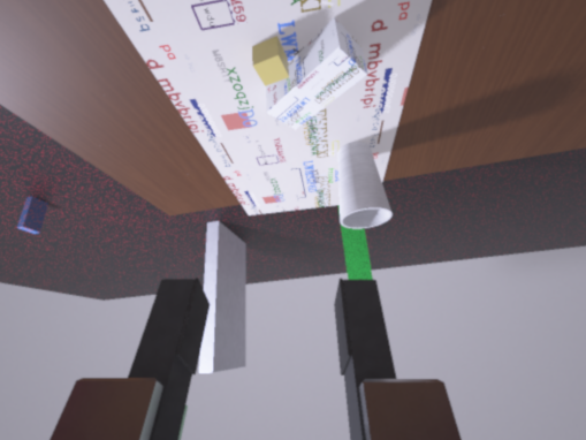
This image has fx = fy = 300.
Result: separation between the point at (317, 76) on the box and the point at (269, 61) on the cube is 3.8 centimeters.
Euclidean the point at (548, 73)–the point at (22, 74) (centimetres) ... 47.3
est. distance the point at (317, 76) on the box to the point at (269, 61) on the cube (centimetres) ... 3.8
